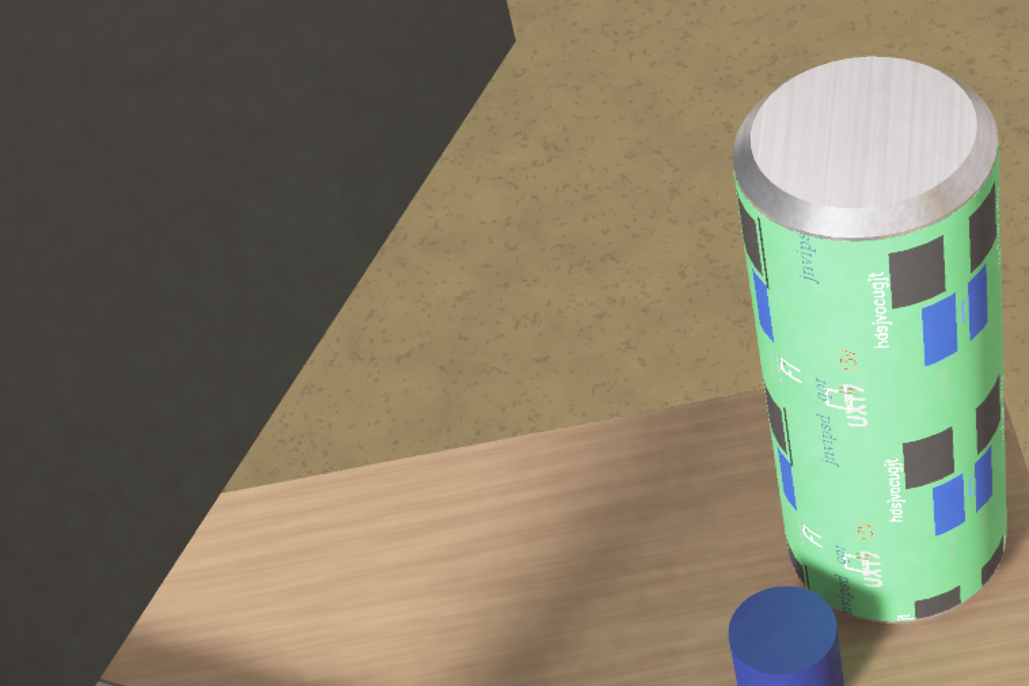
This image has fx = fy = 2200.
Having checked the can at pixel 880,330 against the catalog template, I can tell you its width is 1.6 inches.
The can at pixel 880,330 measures 1.6 inches across.
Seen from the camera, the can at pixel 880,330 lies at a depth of 13.7 inches.
